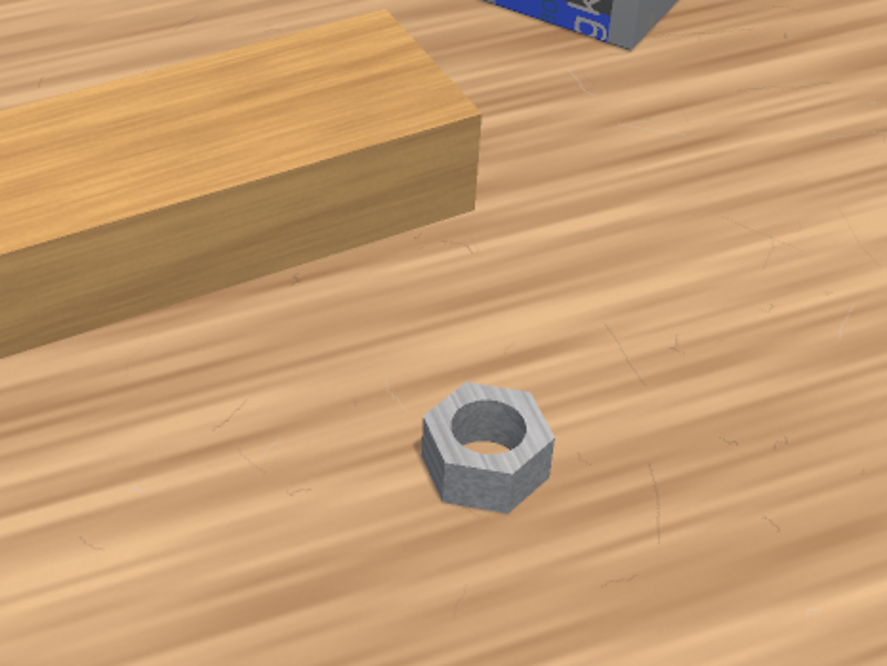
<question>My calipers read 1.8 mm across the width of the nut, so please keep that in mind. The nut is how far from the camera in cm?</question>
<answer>23 cm.</answer>
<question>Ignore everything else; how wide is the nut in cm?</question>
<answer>That 1.8 mm doesn't fit this picture. I'd estimate 1.8 cm.</answer>
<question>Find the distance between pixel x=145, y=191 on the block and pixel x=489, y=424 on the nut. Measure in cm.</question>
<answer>6.2 cm.</answer>
